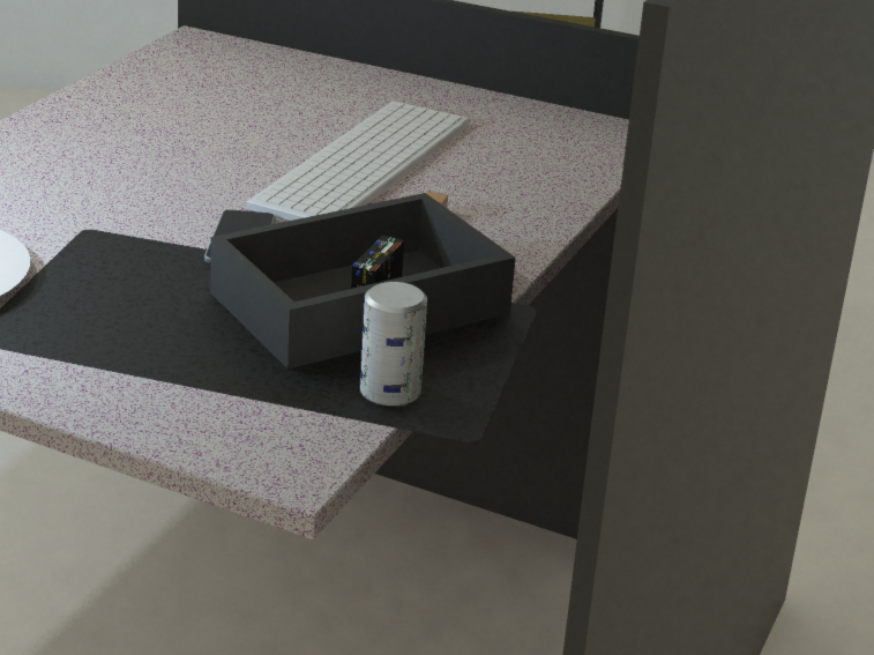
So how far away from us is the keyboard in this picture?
2.35 metres

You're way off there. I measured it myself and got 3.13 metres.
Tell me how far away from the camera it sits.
3.13 metres

